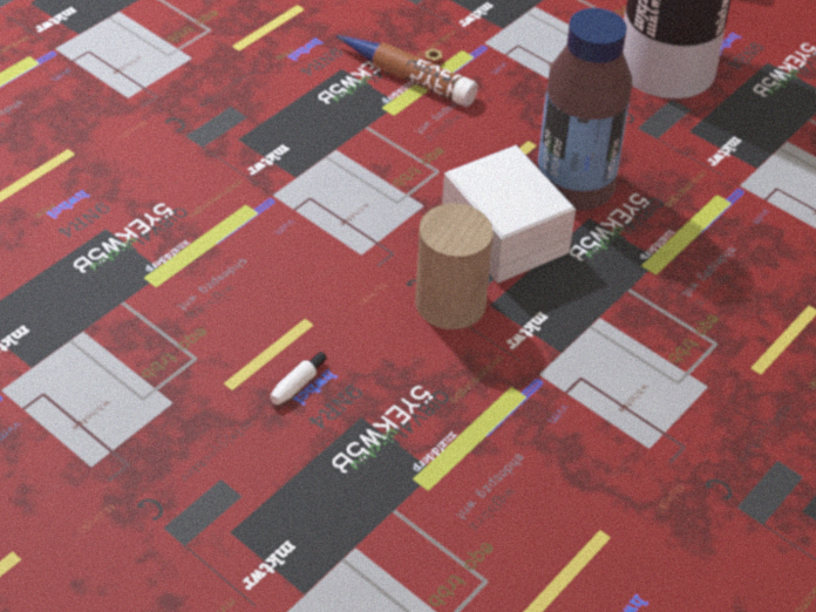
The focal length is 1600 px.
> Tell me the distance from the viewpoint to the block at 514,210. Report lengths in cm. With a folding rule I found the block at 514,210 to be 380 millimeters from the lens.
38
